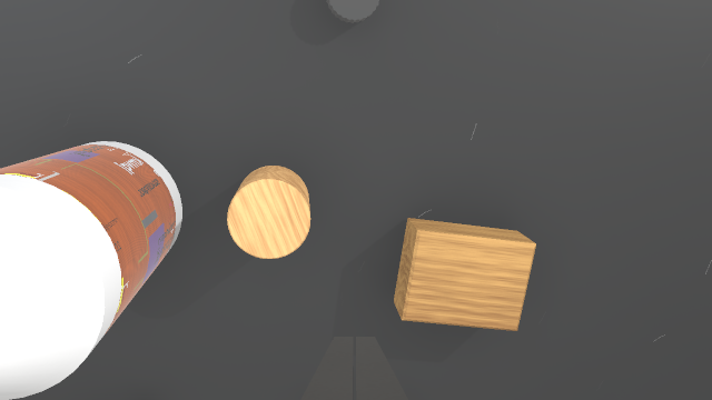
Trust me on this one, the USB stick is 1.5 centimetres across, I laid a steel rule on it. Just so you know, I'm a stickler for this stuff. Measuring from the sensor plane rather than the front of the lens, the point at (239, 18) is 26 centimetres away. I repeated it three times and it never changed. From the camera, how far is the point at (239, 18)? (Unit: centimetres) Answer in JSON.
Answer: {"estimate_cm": 26}
